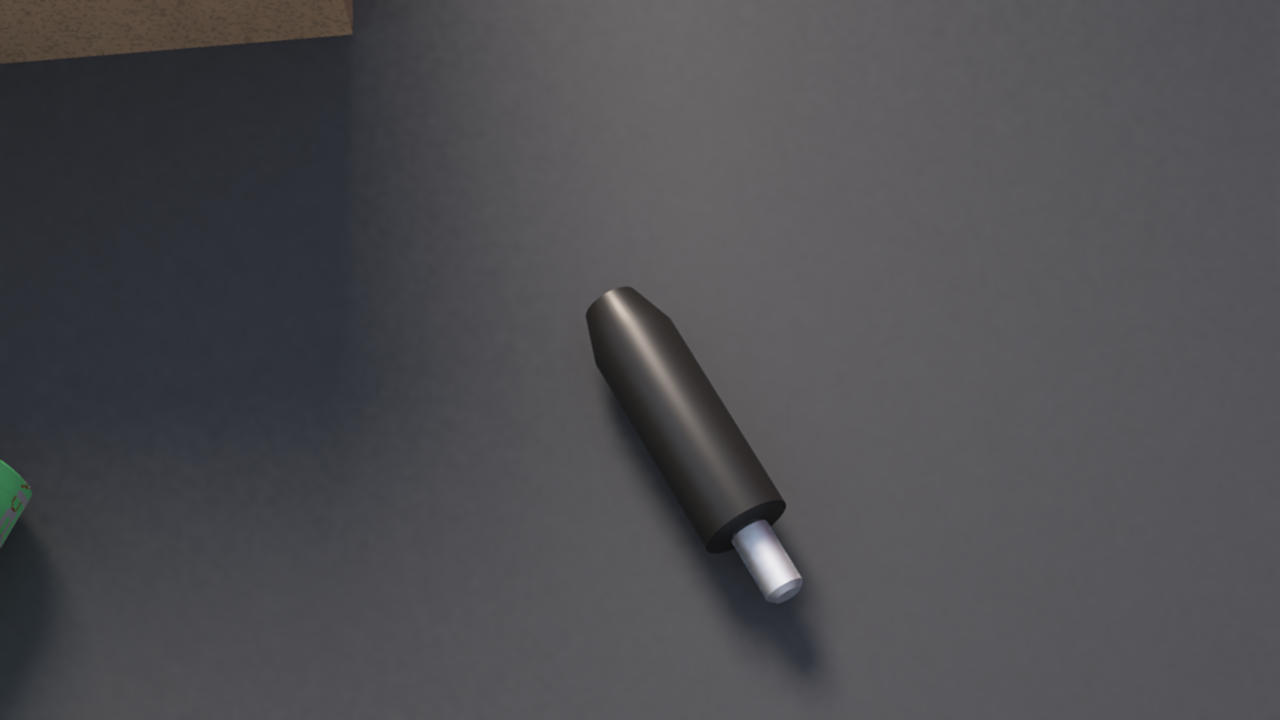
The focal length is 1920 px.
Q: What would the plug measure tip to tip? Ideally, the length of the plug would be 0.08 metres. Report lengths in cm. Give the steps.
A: Distance ≈ 26.0 cm
Opposite edges: (606, 293), (789, 598)
Apparent span = √((789 - 606)² + (598 - 293)²) = 356 px
Actual span = distance · apparent span / focal length = 26.0 · 356 / 1920 = 4.8 cm
